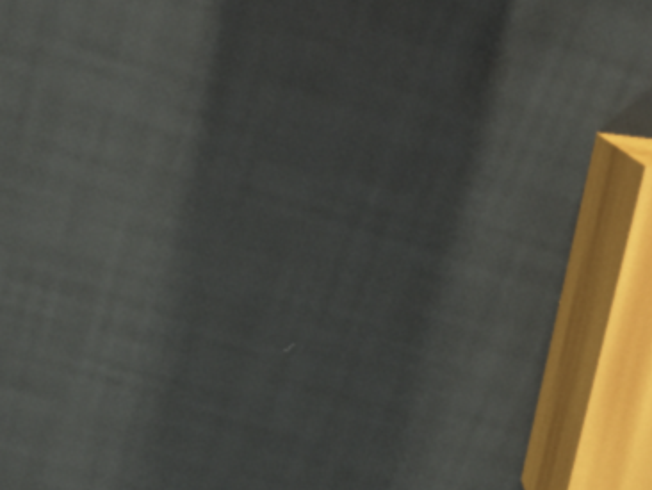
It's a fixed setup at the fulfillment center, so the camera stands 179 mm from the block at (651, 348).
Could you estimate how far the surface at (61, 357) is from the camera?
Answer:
220 mm.
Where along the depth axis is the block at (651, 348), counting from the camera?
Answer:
The camera is 179 mm from the block at (651, 348).
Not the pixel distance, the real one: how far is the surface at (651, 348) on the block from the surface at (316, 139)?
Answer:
It comes to 93 mm.
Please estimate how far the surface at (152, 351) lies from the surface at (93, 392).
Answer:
21 mm
